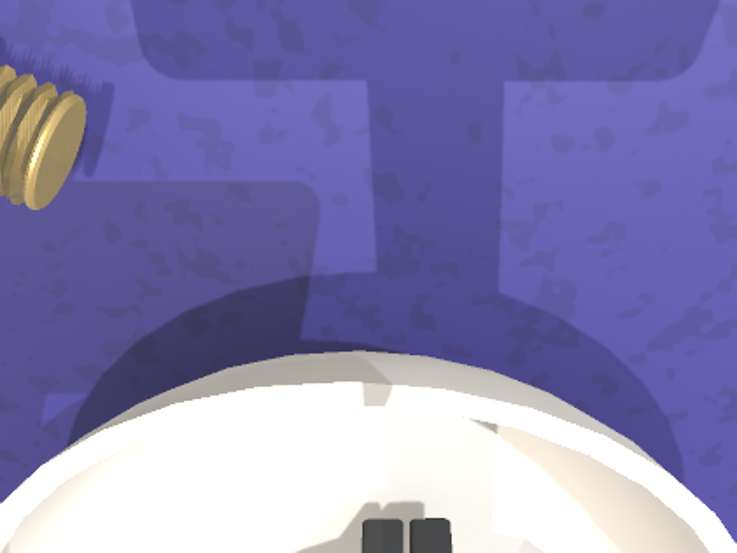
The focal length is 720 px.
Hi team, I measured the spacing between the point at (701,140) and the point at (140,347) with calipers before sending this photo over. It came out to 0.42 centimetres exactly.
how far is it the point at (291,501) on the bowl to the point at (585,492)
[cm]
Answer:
4.8 centimetres
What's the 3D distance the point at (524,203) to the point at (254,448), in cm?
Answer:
5.7 centimetres
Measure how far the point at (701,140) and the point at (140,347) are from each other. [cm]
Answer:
It looks closer to 8.4 centimetres, so I'd double-check that 0.42 centimetres.
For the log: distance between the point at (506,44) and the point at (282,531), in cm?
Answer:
8.8 centimetres
